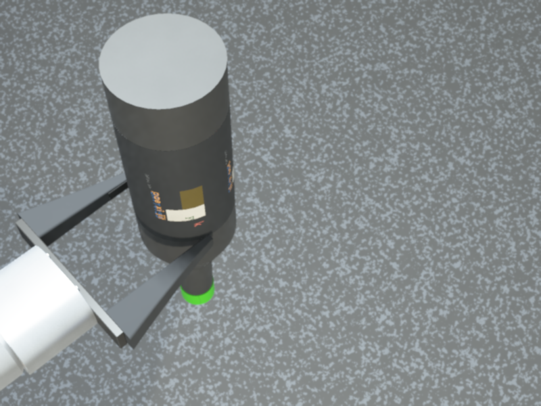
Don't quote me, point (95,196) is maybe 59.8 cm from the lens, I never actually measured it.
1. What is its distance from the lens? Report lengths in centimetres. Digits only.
61.1
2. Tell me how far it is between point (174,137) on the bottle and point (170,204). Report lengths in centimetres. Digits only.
7.5
